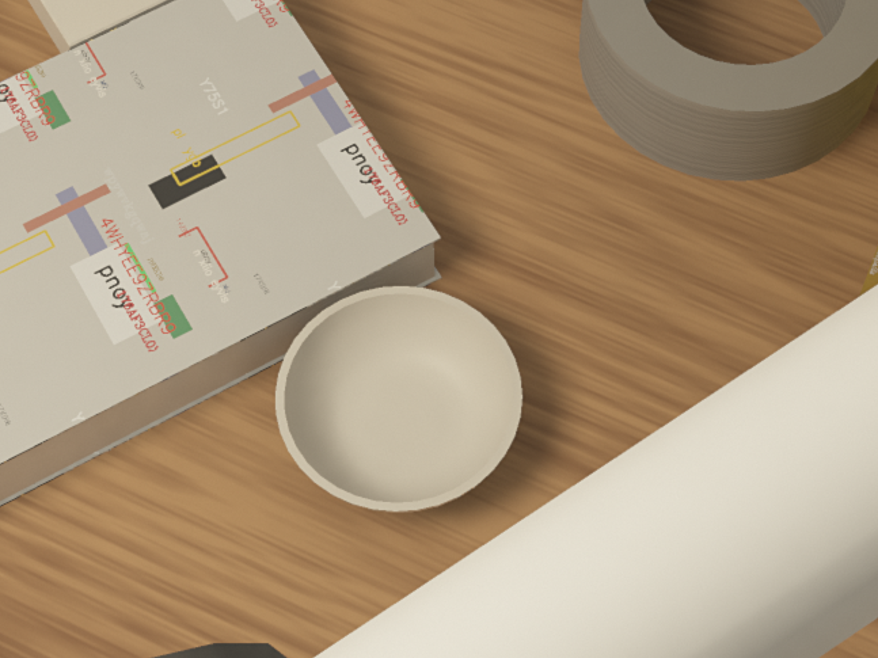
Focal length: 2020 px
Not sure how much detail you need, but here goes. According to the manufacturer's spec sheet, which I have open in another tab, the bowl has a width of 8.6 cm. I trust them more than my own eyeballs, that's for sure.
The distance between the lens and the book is 73.6 cm.
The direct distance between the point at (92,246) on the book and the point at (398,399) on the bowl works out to 12.4 cm.
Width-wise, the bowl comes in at 8.6 cm.
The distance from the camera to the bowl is 73.5 cm.
